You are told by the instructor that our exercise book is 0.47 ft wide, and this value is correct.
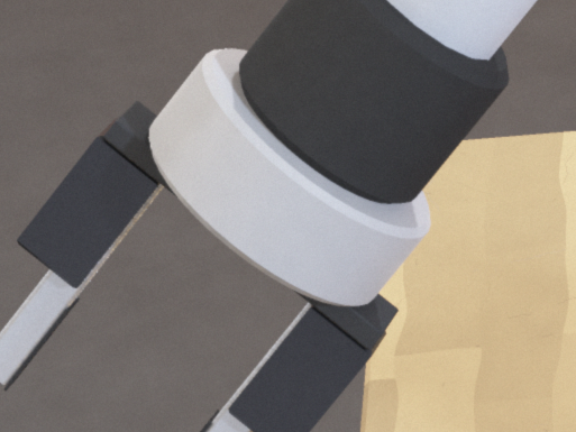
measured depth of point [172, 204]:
10 ft
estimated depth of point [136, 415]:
9 ft
